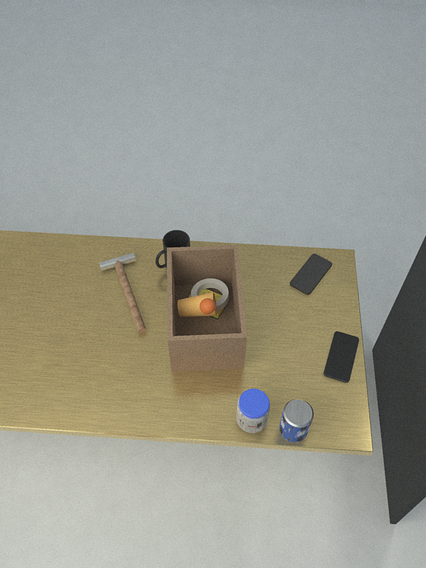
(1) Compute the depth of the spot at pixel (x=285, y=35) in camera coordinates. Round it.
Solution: 12 ft
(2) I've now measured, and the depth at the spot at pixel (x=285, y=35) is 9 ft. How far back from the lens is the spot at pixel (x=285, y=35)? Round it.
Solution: 9 ft
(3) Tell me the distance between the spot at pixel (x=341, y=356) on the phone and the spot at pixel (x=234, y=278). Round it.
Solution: 1 ft
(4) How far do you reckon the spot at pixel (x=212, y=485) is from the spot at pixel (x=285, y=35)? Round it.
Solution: 7 ft
